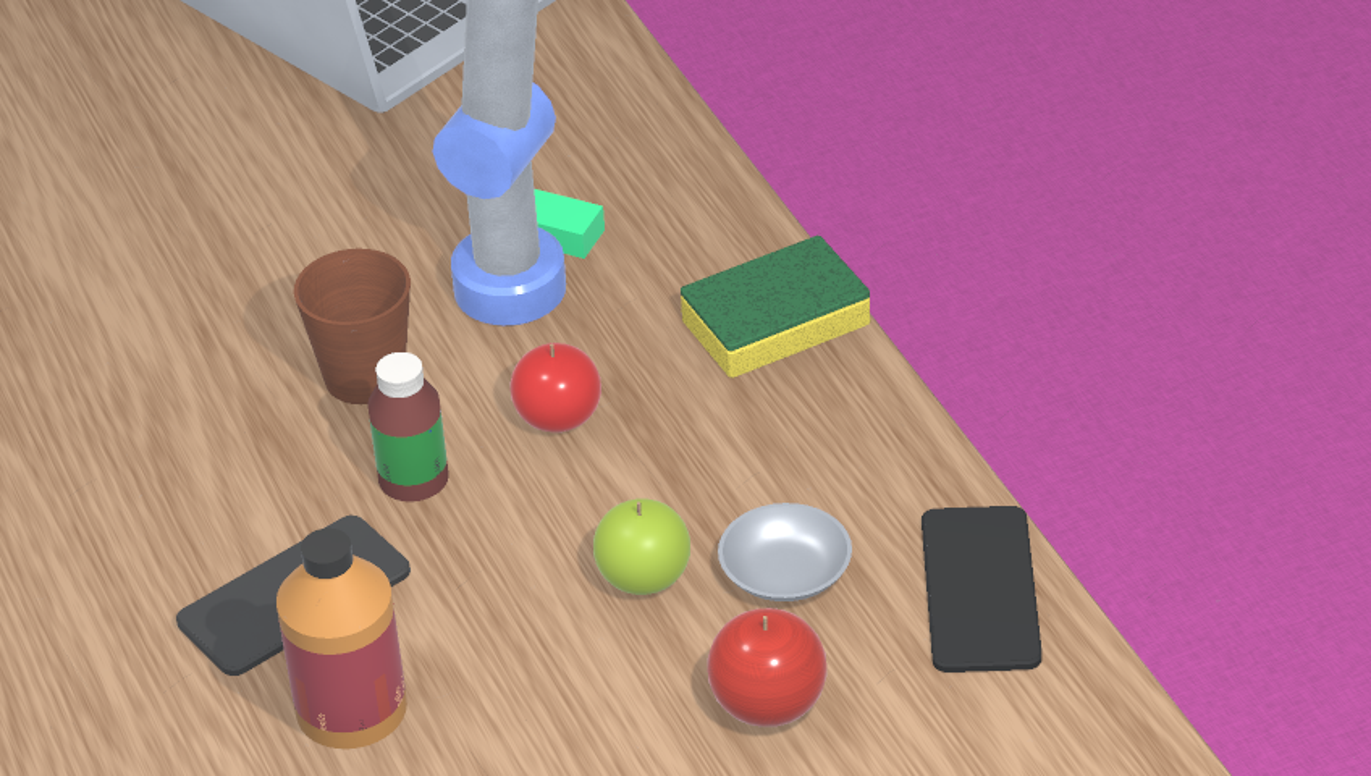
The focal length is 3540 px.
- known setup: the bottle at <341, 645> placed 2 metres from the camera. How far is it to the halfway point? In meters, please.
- 1 metre
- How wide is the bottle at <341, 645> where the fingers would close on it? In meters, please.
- 0.07 metres
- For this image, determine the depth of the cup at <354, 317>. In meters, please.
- 2.3 metres
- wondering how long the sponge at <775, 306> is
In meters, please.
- 0.11 metres
